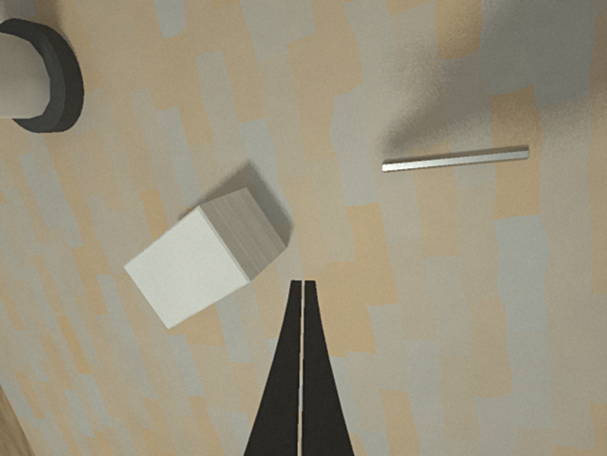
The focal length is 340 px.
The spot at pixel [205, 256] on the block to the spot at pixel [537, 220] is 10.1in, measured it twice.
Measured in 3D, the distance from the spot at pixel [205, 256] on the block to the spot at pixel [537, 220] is 10.1in.
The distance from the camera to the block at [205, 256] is 10.7in.
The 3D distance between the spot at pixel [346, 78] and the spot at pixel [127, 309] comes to 15.2in.
